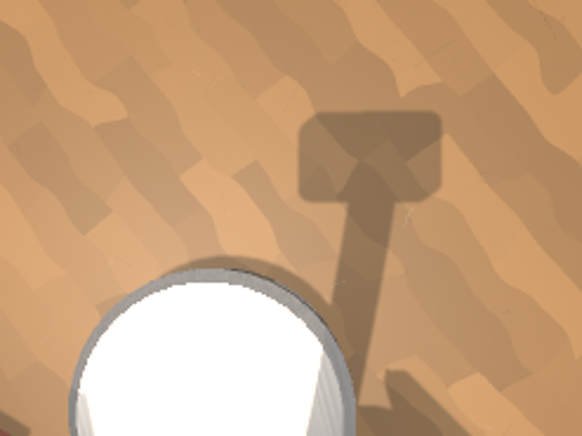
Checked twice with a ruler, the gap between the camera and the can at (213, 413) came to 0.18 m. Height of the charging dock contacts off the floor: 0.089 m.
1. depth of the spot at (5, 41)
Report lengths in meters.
0.225
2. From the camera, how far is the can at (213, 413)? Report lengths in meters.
0.18
